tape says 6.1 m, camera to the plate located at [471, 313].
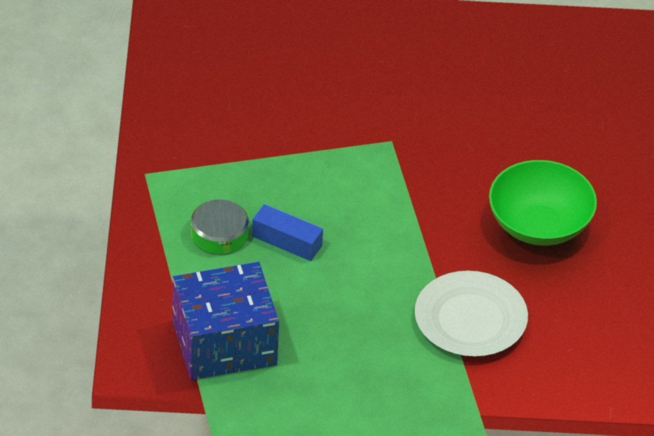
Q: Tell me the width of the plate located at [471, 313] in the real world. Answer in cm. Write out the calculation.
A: Distance ≈ 610.0 cm (from the question)
Opposite edges: (415, 313), (527, 313)
Size in pixels = 527 − 415 = 112 px
Focal length ≈ 3510 px
True size = distance × size in pixels ÷ focal length = 610.0 × 112 ÷ 3510 = 19.5 cm
